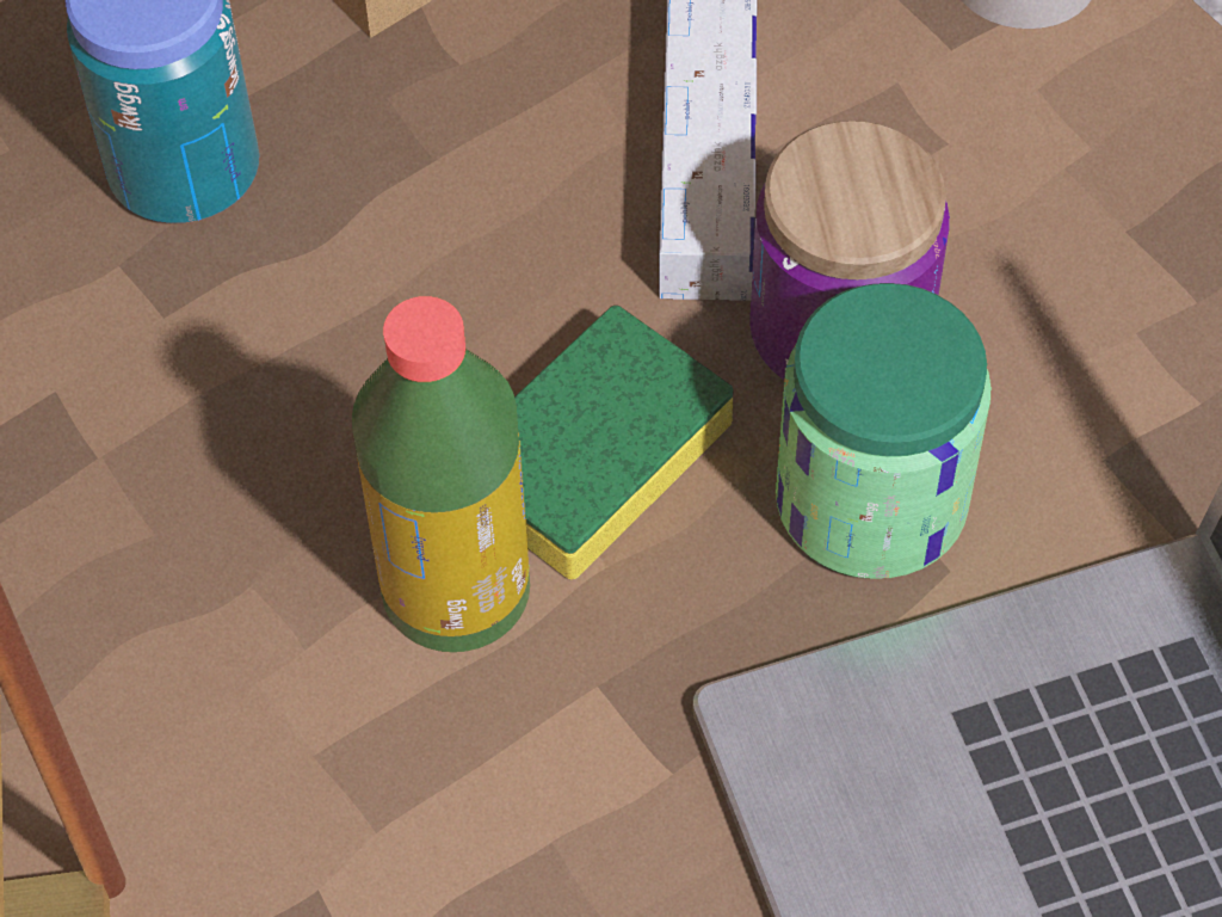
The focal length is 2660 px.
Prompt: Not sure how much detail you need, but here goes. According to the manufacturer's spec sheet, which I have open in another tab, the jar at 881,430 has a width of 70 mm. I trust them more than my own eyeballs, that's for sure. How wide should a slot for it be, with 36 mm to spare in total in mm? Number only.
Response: 106

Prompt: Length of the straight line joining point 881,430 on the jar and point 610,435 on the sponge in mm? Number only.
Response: 126

